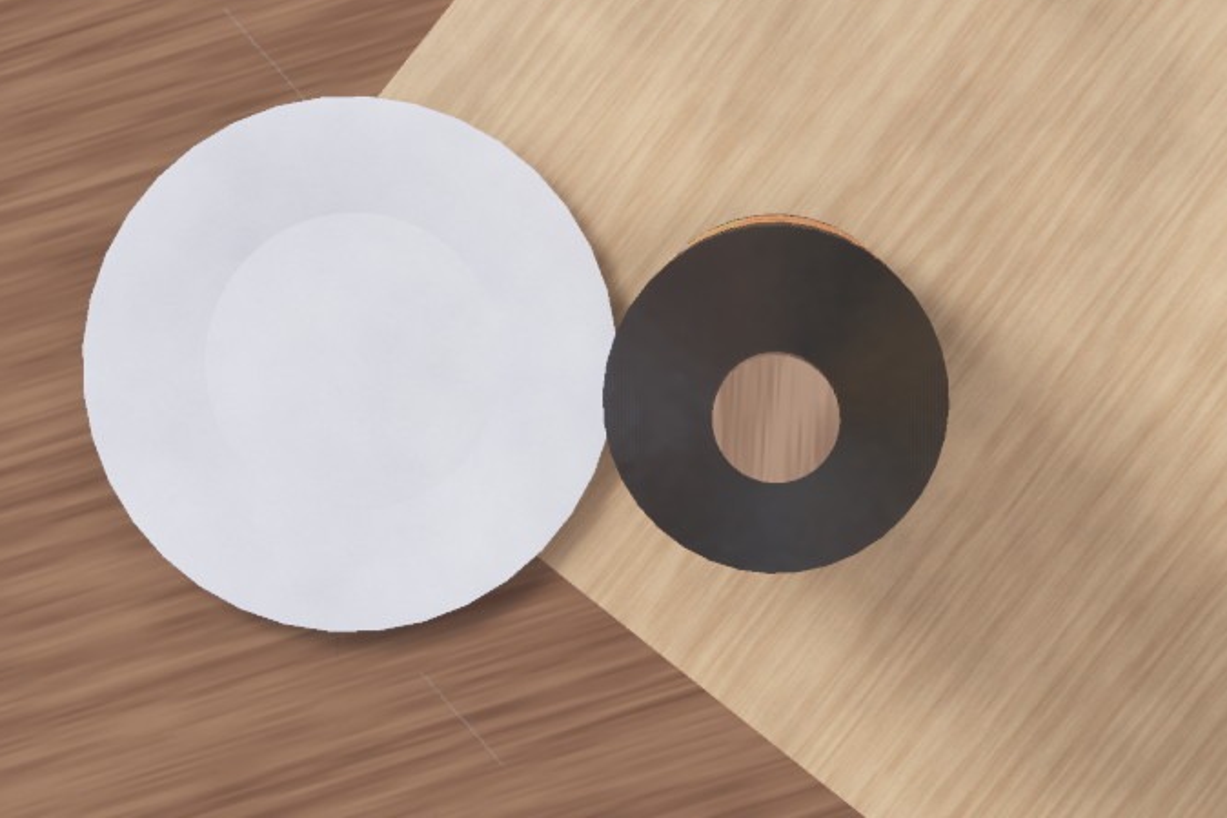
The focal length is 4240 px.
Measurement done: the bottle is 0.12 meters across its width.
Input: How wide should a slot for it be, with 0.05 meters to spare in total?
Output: 0.17 meters
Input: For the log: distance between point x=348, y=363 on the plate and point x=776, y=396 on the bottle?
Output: About 0.461 meters
